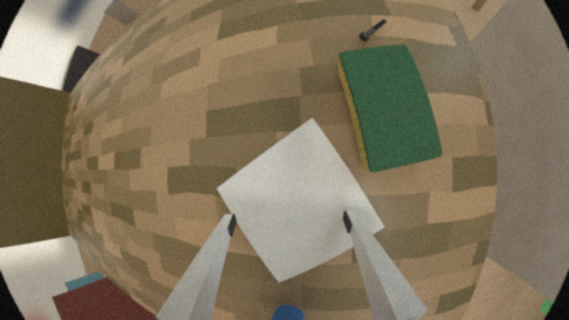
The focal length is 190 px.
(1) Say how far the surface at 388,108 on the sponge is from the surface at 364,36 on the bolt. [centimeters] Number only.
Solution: 7.8
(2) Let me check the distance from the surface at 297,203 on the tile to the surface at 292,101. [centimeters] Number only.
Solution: 8.3
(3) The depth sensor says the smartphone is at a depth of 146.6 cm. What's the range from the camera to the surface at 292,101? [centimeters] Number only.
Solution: 15.4
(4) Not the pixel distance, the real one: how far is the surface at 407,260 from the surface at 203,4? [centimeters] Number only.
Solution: 38.9
